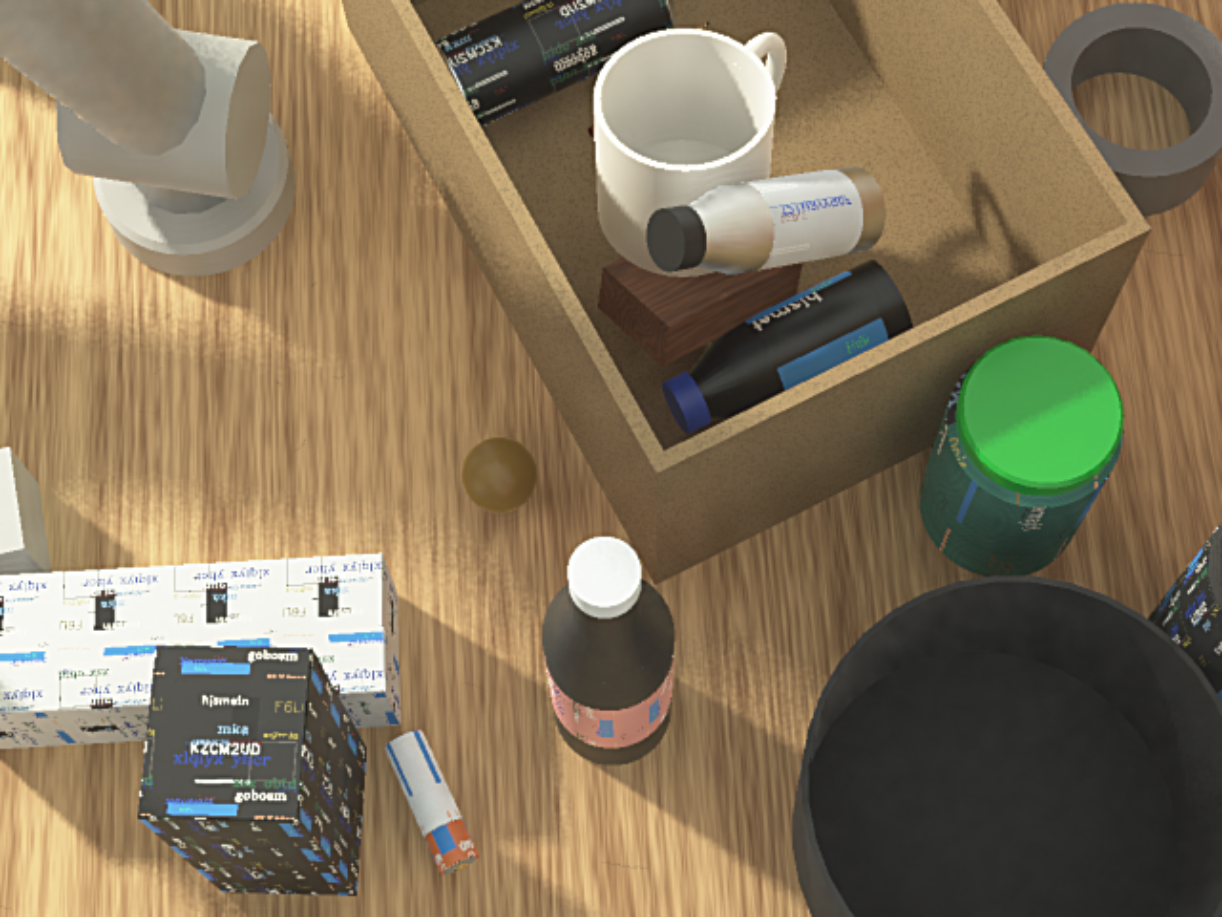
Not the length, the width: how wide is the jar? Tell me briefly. About 80 millimeters.
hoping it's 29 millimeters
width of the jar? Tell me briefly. roughly 80 millimeters
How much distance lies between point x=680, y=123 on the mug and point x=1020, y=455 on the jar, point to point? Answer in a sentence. I get 267 millimeters.
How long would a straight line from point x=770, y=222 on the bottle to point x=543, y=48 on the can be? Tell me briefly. Roughly 221 millimeters in a straight line.
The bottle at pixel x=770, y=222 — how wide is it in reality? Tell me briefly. About 42 millimeters.
